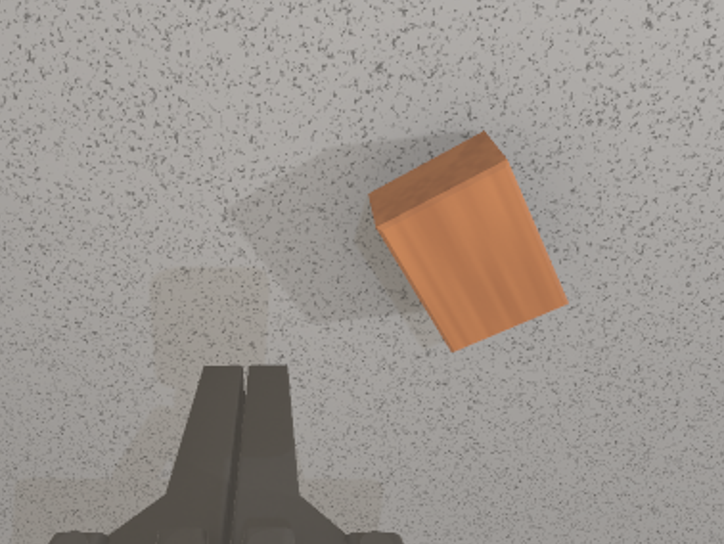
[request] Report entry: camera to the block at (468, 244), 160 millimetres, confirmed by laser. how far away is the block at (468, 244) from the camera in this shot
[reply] 160 millimetres
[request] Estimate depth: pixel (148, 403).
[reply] 215 millimetres
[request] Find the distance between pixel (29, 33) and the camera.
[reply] 141 millimetres
